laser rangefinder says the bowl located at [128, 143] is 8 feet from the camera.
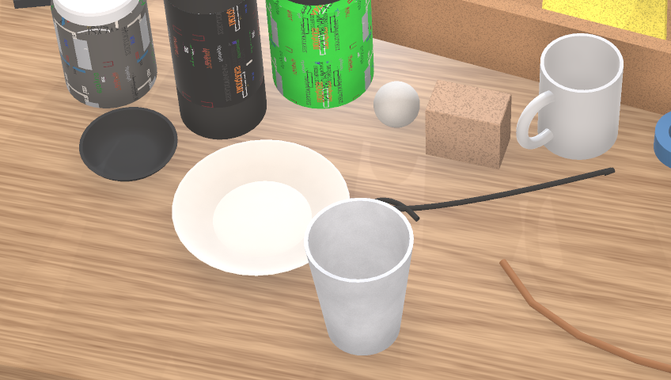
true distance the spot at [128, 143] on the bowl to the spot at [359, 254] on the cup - 1 foot
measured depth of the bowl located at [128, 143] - 8 feet
